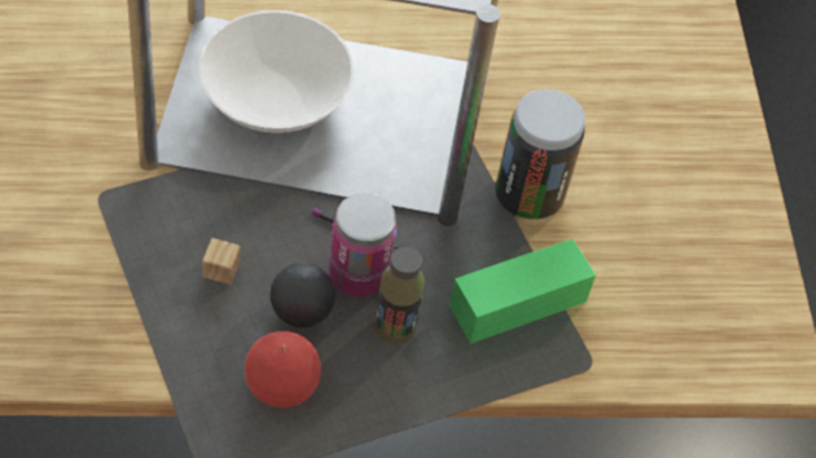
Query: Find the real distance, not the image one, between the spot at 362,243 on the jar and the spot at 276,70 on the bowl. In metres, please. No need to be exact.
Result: around 0.3 m
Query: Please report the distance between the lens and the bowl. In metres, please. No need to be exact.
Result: around 1.8 m
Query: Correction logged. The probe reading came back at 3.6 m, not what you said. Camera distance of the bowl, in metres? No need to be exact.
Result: 3.6 m
